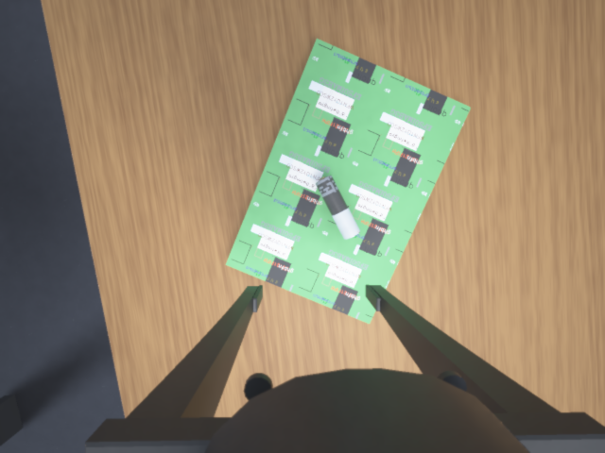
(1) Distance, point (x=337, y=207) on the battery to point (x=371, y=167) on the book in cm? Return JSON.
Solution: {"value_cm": 4.5}
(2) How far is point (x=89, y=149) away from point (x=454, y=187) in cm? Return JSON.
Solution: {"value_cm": 30.8}
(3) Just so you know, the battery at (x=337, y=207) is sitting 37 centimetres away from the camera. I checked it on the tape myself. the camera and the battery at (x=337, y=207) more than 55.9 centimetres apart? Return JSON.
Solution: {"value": false}
